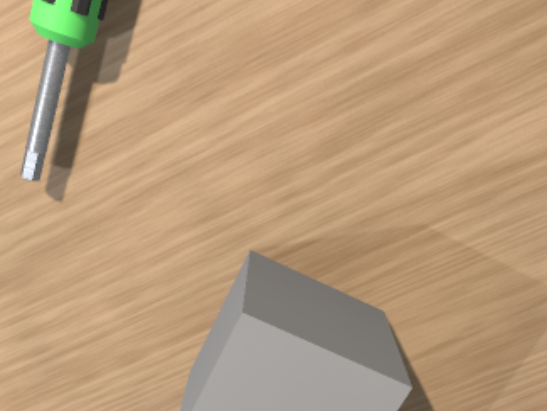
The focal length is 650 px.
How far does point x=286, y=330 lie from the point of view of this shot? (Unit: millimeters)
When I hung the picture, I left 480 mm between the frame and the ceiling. 184
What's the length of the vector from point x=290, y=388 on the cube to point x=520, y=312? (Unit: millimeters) 104
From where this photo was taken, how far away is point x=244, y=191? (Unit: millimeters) 230
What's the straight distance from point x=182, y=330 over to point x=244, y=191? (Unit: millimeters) 60
